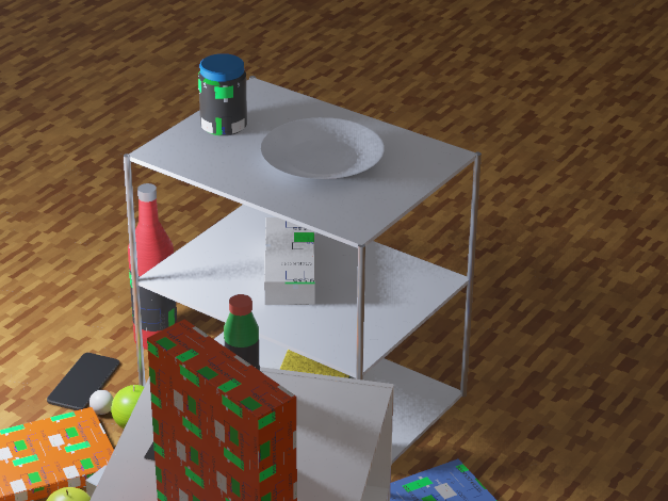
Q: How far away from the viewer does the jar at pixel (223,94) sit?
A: 8.6 feet.
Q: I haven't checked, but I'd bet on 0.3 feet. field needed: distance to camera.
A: 8.6 feet.
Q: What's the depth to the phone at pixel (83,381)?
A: 9.4 feet.
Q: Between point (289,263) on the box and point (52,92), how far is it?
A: 4.1 feet.
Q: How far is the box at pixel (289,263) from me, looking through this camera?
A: 8.8 feet.
